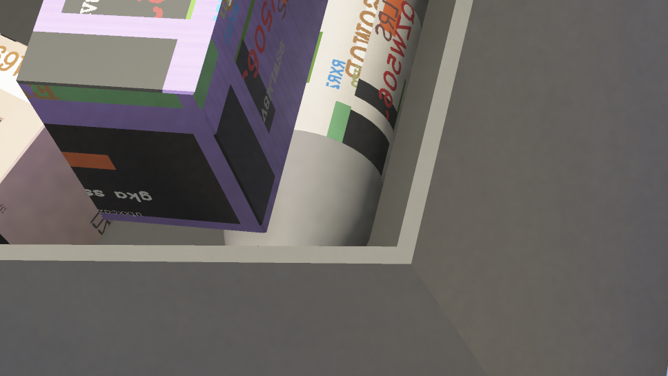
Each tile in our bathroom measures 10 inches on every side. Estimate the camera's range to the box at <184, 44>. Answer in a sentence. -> Relative to the camera, the box at <184, 44> sits at a depth of 28 inches.
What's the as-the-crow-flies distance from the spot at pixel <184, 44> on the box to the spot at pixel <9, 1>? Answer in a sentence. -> The vector from the spot at pixel <184, 44> on the box to the spot at pixel <9, 1> has a length of 12 inches.
